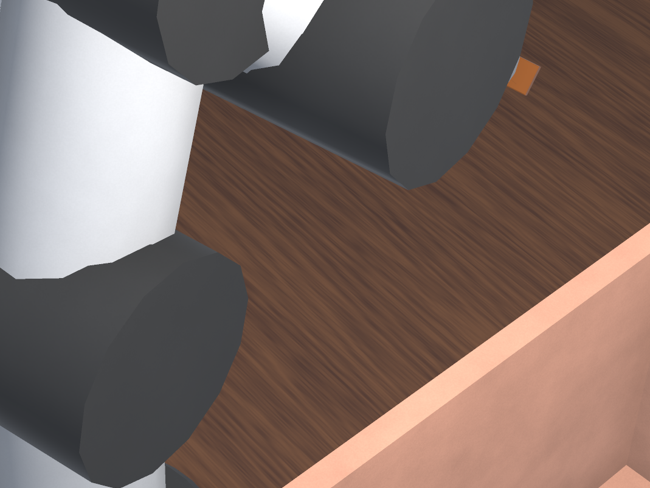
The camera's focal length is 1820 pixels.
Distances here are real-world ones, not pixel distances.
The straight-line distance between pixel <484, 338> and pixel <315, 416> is 11.5 cm.
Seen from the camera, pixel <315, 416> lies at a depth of 98.8 cm.
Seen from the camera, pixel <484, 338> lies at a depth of 103.6 cm.
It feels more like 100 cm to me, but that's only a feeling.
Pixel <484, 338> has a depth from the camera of 103.6 cm.
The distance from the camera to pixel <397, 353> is 102.5 cm.
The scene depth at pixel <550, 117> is 118.8 cm.
